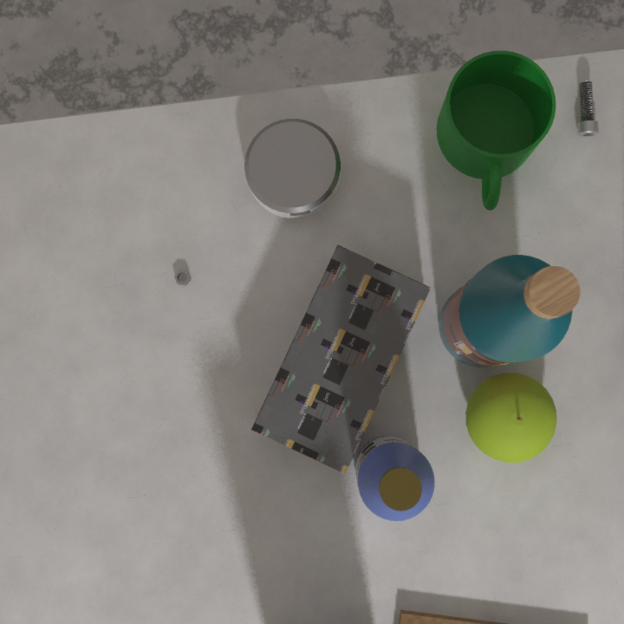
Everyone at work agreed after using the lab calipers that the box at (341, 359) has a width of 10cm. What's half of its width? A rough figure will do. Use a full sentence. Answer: Going by the figure you gave, it's 5cm.
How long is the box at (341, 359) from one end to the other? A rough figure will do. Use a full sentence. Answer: The true length of the box at (341, 359), not its pixel size, is 20cm.
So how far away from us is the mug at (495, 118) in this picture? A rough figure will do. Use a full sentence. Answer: Measured from the camera, the mug at (495, 118) is 102cm away.
